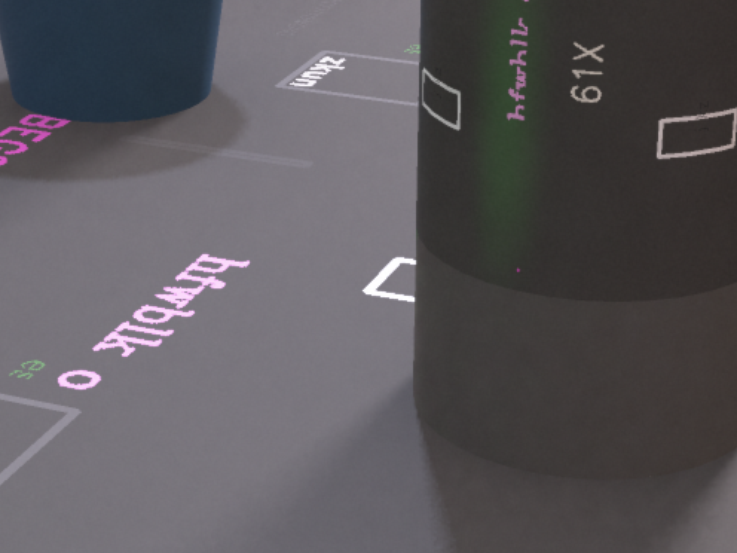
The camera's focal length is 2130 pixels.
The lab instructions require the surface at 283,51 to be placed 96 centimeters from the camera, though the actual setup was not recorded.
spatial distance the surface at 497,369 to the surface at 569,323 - 2 centimeters
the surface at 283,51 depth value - 70 centimeters
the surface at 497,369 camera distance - 43 centimeters
